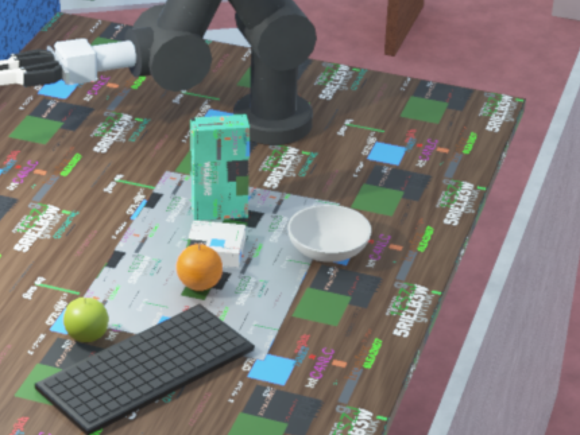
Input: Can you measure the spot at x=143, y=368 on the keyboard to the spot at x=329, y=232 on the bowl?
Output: ~0.46 m
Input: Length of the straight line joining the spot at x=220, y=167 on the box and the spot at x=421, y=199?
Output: ~0.36 m
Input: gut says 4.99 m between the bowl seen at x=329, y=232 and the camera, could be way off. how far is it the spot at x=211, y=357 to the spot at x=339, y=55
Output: ~2.3 m
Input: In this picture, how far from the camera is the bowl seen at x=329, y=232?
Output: ~2.74 m
